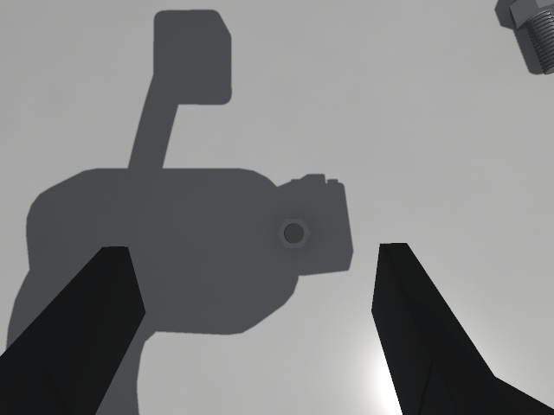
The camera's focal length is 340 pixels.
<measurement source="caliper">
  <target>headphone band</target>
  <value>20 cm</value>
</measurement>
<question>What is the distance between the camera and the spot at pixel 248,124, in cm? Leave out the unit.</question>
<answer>16</answer>
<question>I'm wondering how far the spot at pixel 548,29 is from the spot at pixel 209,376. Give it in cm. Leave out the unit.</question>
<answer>21</answer>
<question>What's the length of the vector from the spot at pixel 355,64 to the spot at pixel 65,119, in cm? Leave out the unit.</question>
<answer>14</answer>
